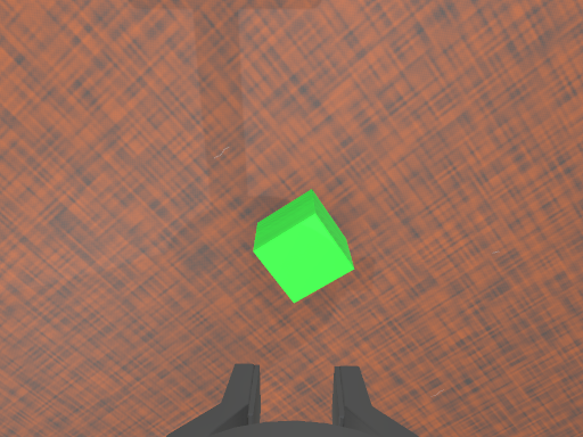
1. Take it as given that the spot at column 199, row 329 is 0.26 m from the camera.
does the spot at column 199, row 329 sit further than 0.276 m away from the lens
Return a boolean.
False
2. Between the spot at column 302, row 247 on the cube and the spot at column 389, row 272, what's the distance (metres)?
0.068 m
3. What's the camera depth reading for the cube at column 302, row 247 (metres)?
The depth is 0.202 m.
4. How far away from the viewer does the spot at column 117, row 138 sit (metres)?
It's 0.216 m away.
